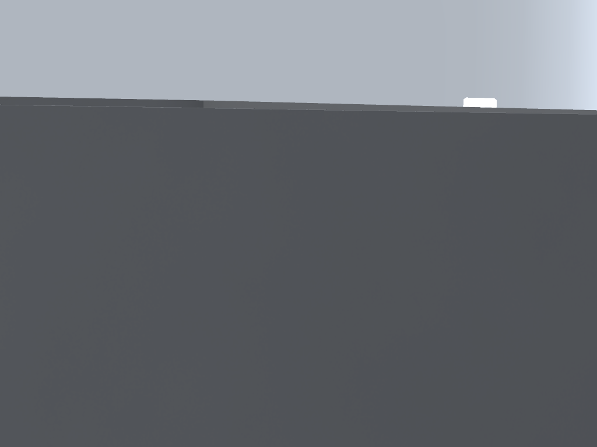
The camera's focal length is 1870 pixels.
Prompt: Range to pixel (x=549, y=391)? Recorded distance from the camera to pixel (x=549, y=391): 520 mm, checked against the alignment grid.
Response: 520 mm.

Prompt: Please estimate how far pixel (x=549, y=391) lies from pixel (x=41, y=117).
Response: 171 mm.

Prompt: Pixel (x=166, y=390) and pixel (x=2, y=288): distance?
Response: 51 mm.

